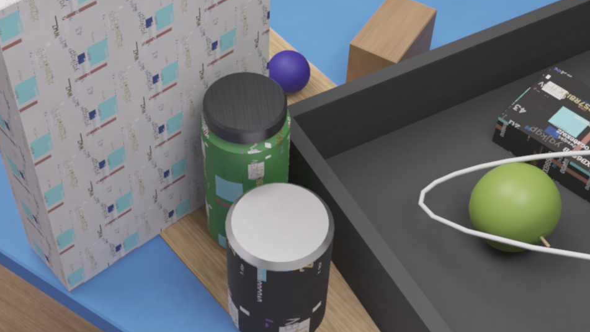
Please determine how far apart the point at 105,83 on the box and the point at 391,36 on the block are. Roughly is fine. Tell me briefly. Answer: Roughly 0.31 m.
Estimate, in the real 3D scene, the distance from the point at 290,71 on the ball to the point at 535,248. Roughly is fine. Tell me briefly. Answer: Straight line: 0.28 m.
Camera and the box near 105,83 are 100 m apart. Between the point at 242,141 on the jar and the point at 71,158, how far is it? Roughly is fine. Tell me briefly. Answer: Roughly 0.11 m.
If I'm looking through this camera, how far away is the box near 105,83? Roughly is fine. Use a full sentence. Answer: Roughly 0.62 m. The 100 m figure must have the wrong number or unit.
